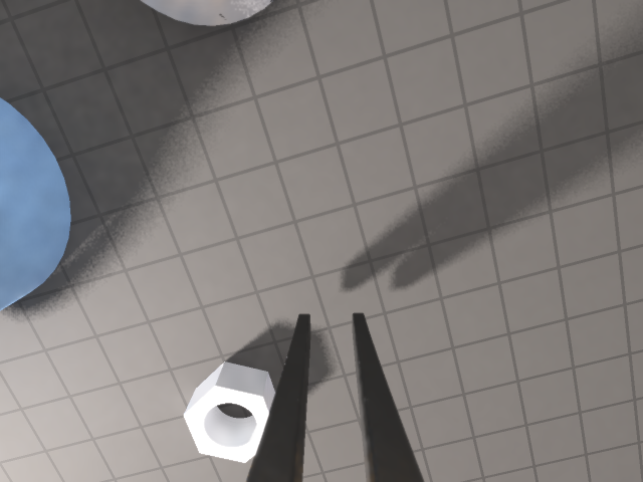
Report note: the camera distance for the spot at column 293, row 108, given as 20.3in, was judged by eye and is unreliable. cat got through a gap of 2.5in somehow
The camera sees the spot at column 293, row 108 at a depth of 4.7in.
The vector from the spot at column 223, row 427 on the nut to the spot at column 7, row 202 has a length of 3.6in.
